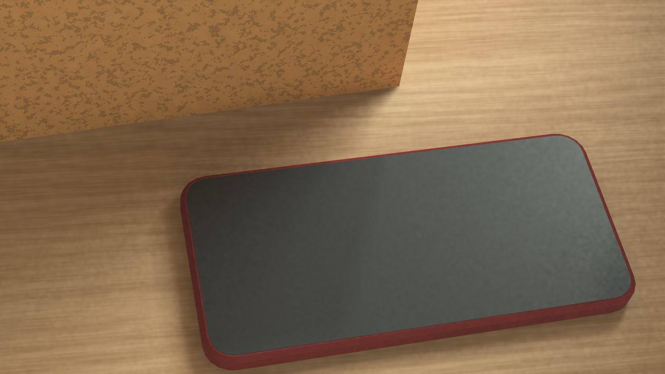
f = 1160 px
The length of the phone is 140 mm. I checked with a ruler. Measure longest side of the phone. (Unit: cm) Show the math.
Actual size = 14.0 cm (your figure)
No estimate is needed, so the answer is 14.0 cm.
